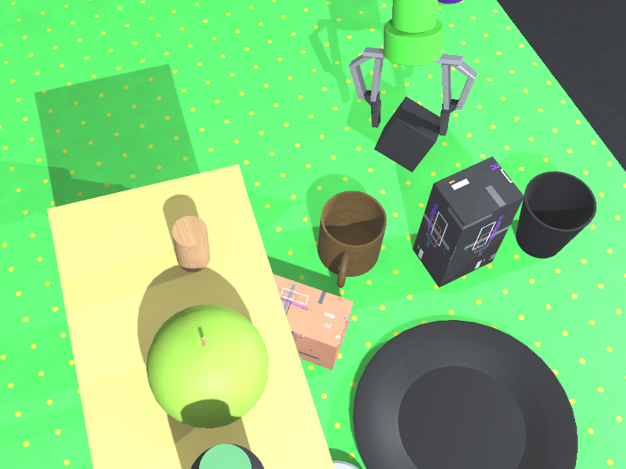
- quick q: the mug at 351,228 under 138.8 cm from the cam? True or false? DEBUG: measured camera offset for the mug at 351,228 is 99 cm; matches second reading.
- True.
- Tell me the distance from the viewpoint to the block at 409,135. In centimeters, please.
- 88.9 cm.
